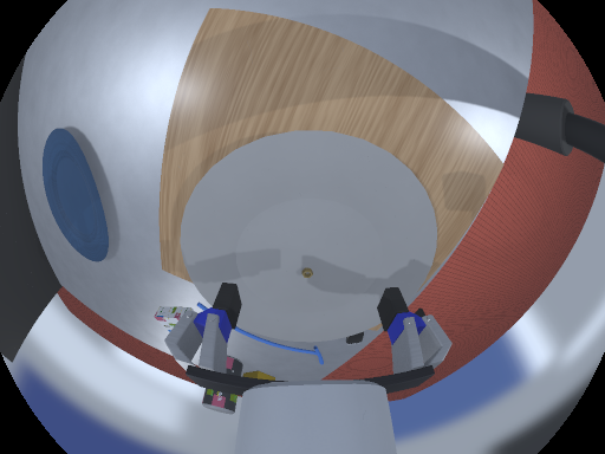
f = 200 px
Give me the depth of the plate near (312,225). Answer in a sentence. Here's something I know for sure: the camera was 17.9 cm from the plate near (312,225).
That's 17.9 cm.
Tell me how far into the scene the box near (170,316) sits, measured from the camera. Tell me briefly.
24.6 cm from the camera.
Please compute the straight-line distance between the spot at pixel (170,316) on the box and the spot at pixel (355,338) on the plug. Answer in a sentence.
It comes to 28.4 cm.
